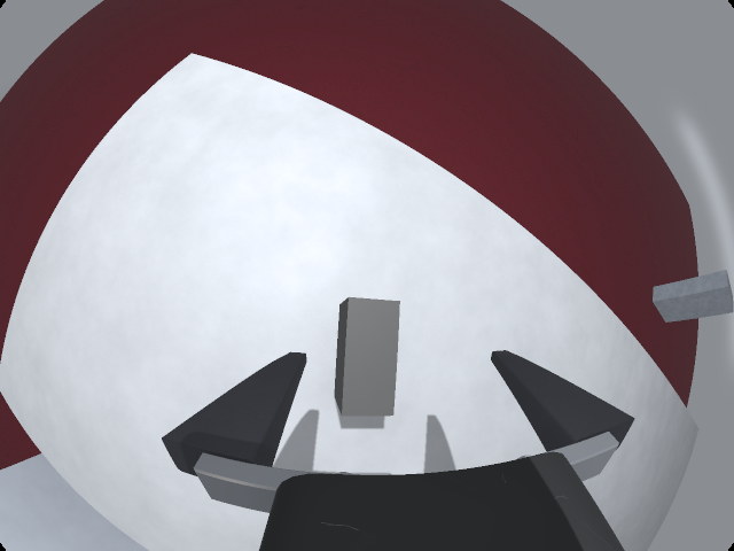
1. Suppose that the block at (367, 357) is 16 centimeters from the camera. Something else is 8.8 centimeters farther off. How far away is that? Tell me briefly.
That would be 24.8 centimeters.
